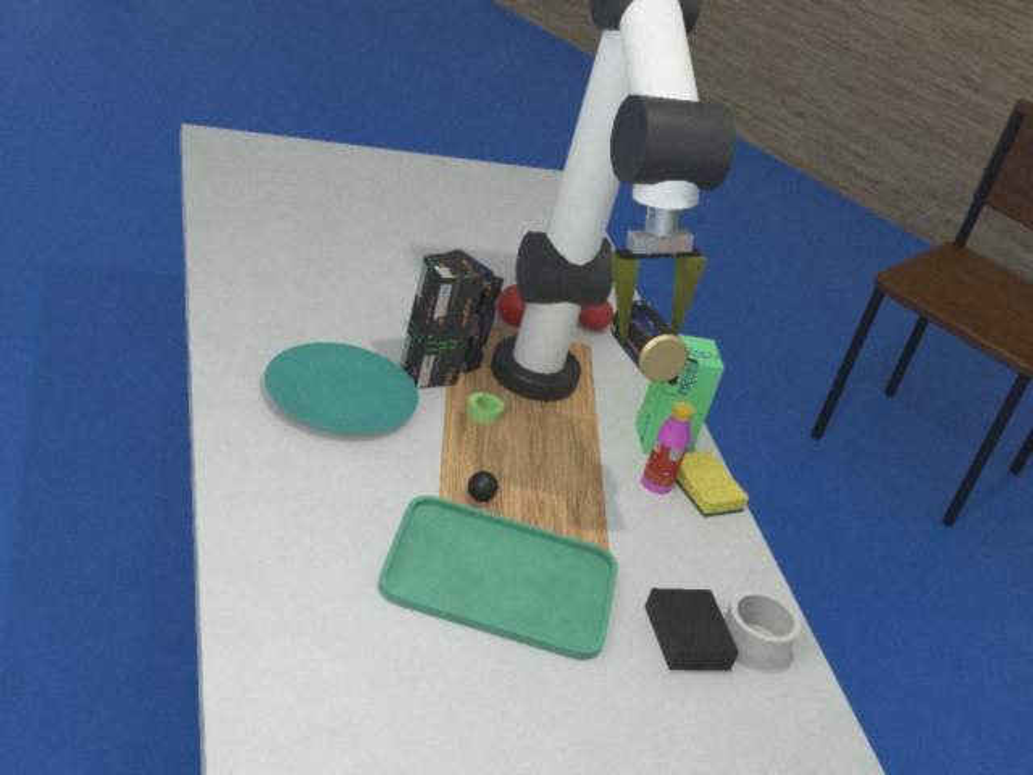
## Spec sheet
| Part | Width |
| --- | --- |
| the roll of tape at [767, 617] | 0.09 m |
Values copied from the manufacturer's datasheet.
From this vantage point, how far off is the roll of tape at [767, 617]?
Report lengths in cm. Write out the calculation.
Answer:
Actual span = 9.0 cm (your figure)
Edge pixels: (727, 614), (791, 644)
Apparent span = sqrt((791 - 727)**2 + (644 - 614)**2) = 71 px
Focal length ~ 1390 px
Depth = focal length * actual span / apparent span = 1390 * 9.0 / 71 = 176.2 cm
